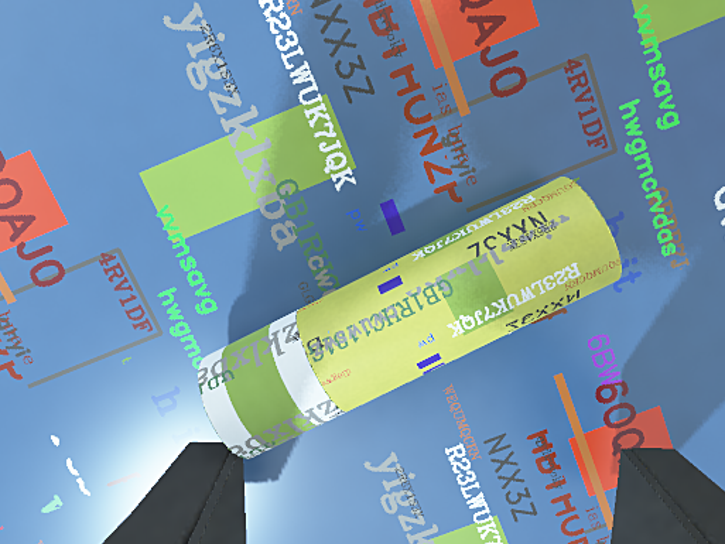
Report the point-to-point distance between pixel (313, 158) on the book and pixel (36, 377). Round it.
0.06 m

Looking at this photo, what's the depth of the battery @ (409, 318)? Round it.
0.08 m

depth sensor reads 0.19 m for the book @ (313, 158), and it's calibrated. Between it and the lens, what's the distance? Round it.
0.19 m

